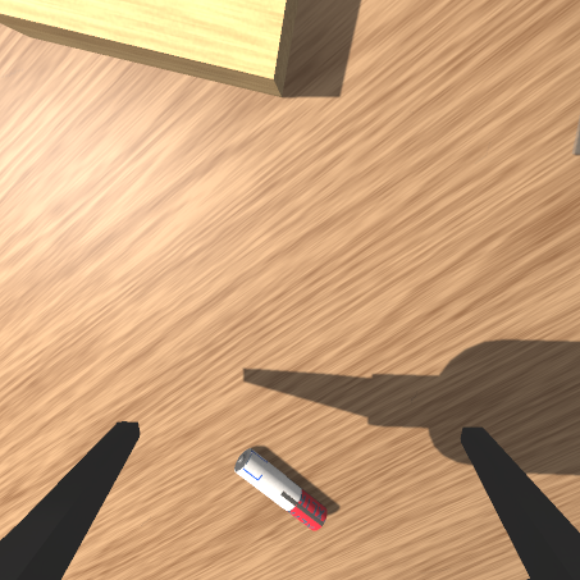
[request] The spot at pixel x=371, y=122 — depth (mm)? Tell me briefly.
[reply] Seen from the camera, the spot at pixel x=371, y=122 lies at a depth of 105 millimetres.
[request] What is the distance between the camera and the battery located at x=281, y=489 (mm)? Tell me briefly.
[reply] The z-distance from the camera to the battery located at x=281, y=489 is 138 millimetres.
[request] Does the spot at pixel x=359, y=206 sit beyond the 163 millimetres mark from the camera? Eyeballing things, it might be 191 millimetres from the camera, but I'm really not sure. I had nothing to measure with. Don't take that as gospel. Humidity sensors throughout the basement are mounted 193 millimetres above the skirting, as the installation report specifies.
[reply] no
